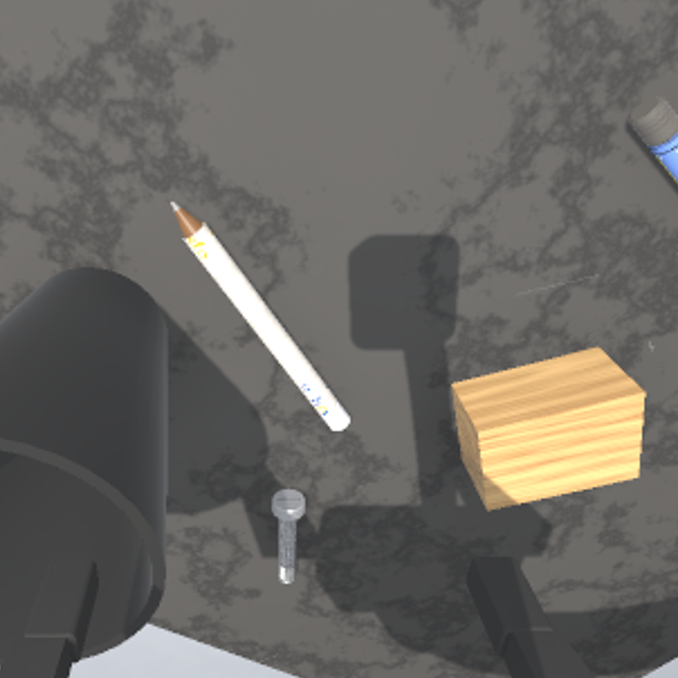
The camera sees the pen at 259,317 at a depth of 21 cm.
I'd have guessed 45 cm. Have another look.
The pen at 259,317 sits 21 cm from the camera.
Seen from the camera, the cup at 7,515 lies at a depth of 16 cm.
